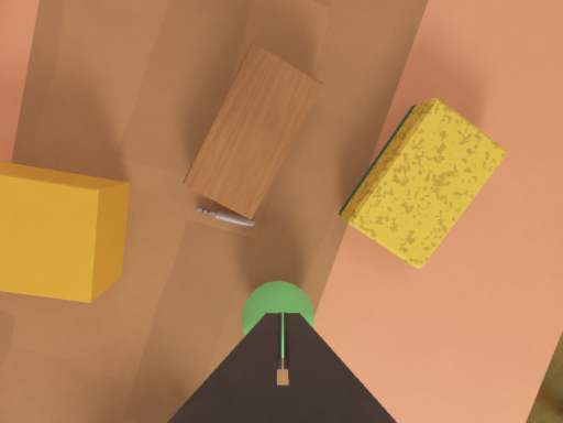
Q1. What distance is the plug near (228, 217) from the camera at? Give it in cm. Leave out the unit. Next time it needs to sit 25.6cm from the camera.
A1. 20.7

